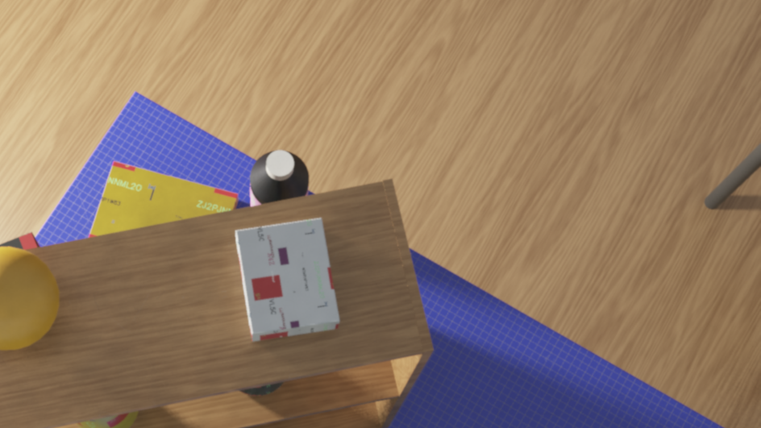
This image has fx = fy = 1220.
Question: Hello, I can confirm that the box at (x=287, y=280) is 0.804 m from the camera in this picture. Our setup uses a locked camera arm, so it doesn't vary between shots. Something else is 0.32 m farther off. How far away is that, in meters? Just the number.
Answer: 1.124

